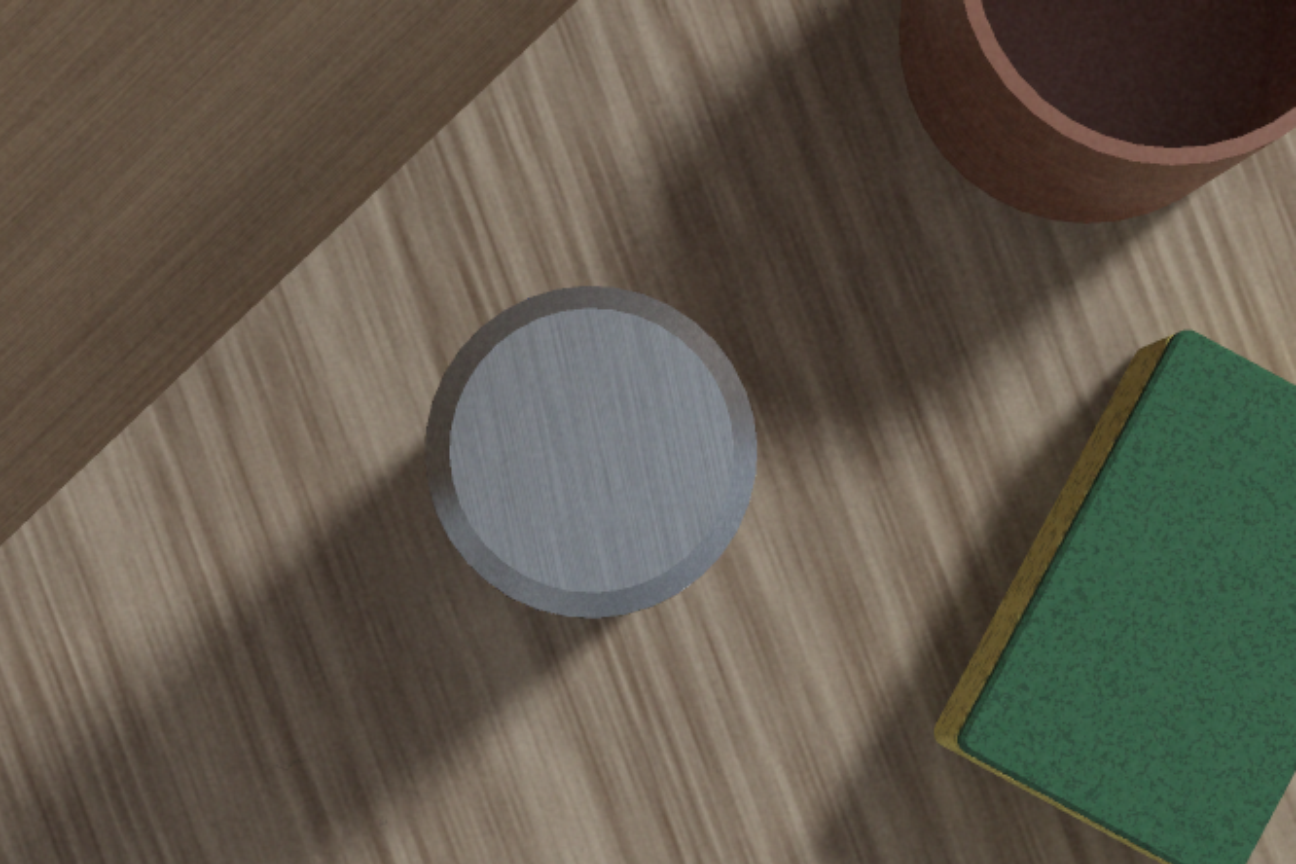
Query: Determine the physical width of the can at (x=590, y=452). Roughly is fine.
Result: It's about 5 cm across.
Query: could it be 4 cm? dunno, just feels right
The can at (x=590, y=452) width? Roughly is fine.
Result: My estimate is 5 cm.
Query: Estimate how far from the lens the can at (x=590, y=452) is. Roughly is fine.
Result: Roughly 47 cm.
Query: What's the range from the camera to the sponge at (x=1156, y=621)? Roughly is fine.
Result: About 56 cm.
